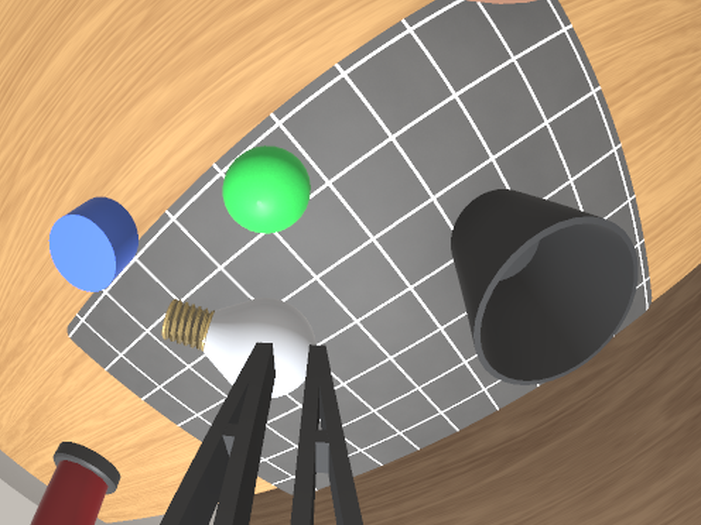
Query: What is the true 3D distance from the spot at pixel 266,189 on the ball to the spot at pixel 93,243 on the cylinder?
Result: approx. 11cm
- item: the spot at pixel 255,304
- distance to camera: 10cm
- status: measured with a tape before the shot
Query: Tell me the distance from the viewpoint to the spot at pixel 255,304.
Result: 10cm
